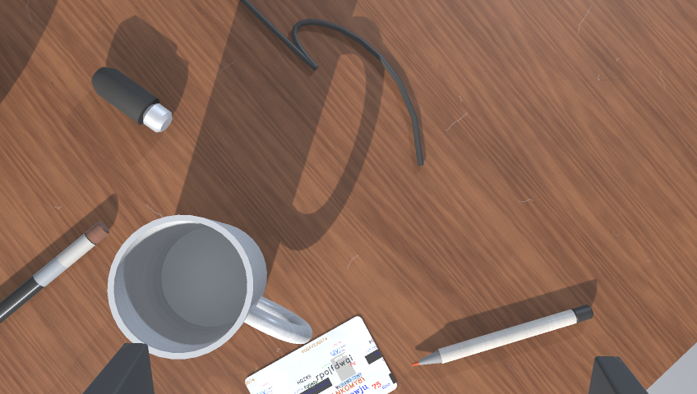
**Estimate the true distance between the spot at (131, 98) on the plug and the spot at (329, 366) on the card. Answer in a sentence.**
The 3D distance between the spot at (131, 98) on the plug and the spot at (329, 366) on the card comes to 214 mm.

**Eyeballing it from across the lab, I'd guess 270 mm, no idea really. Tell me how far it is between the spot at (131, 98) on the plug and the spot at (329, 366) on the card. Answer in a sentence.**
The distance from the spot at (131, 98) on the plug to the spot at (329, 366) on the card is 214 mm.

